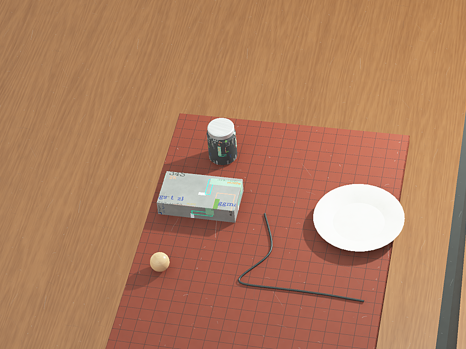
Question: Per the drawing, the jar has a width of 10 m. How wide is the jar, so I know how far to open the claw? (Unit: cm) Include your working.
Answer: 10 m can't be right, so I'll go by the picture.
Depth ~ 342.5 cm
Endpoints: (208, 142), (235, 140)
Apparent size = sqrt((235 - 208)**2 + (142 - 140)**2) = 27 px
Focal length ~ 1490 px
True size = depth * apparent size / focal length = 342.5 * 27 / 1490 = 6.2 cm
